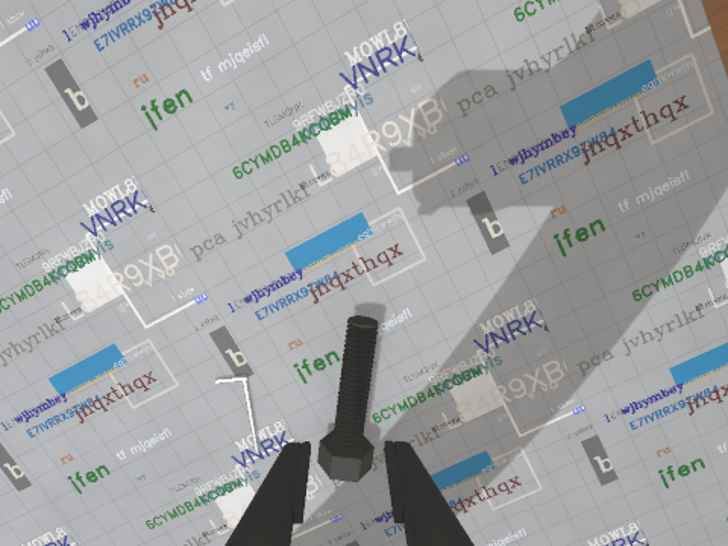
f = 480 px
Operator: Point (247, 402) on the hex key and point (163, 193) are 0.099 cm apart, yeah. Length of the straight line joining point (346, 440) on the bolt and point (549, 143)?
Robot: It's about 21.9 cm.
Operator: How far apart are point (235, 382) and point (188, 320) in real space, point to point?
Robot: Roughly 5.2 cm in a straight line.
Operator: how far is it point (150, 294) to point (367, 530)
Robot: approx 22.5 cm
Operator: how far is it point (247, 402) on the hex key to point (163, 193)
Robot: It looks closer to 14.6 cm, so I'd double-check that 0.099 cm.
